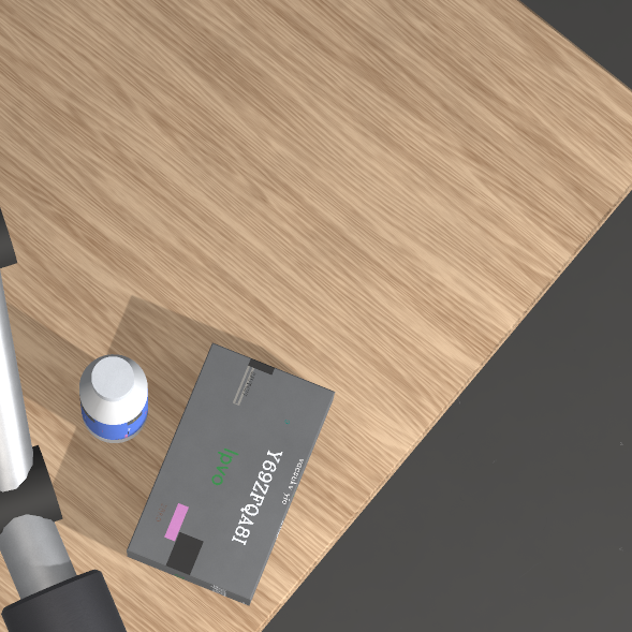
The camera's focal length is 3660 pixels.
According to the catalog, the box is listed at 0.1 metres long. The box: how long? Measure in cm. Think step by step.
Real size ≈ 10.0 cm, as given
Answer: 10.0 cm
